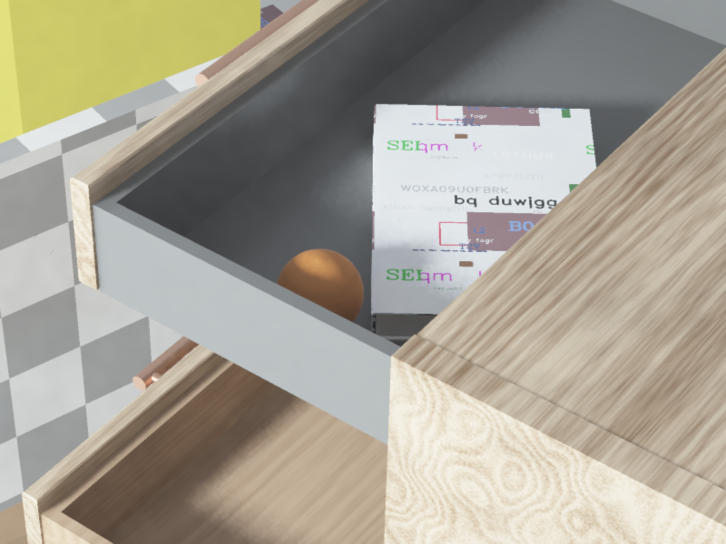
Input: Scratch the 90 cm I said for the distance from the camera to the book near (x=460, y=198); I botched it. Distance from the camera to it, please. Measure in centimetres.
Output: 106.9 cm.
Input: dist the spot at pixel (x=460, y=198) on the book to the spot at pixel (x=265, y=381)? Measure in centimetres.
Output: 31.9 cm.
